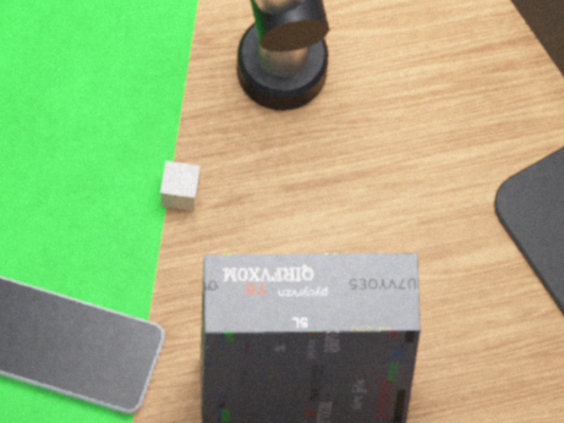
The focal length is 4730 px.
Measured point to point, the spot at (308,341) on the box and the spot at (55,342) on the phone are 1 foot apart.
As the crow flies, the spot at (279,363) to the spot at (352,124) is 1 foot.
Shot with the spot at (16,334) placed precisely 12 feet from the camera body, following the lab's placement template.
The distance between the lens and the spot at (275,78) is 12 feet.
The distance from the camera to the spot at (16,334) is 12 feet.
